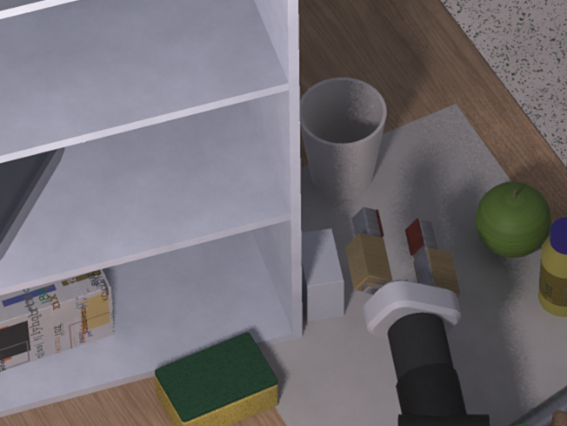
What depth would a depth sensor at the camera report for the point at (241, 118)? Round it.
Relative to the camera, the point at (241, 118) sits at a depth of 3.2 meters.
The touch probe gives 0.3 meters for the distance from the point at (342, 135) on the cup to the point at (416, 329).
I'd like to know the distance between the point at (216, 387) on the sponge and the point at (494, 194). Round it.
As the crow flies, the point at (216, 387) on the sponge to the point at (494, 194) is 0.3 meters.
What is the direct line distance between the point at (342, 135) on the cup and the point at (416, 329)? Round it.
The 3D distance between the point at (342, 135) on the cup and the point at (416, 329) comes to 0.3 meters.
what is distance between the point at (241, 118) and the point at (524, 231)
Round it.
The Euclidean distance from the point at (241, 118) to the point at (524, 231) measures 0.3 meters.
